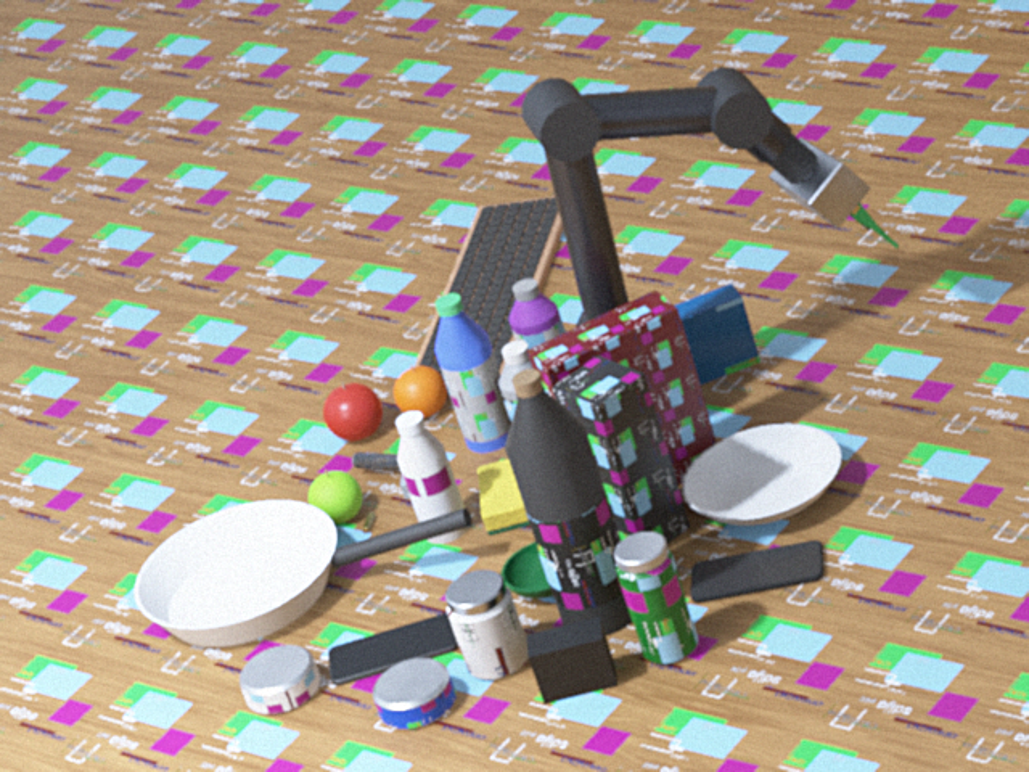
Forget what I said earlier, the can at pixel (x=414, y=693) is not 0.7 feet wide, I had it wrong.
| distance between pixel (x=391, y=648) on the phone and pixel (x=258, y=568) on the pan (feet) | 0.9 |
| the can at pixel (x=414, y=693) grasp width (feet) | 0.3 |
